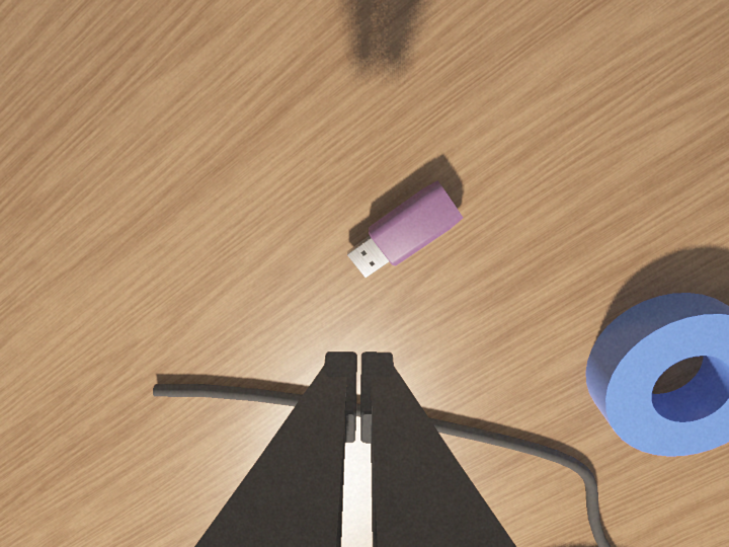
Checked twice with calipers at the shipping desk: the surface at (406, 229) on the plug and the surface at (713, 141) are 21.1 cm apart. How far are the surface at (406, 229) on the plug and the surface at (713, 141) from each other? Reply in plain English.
The answer is 21.1 cm.
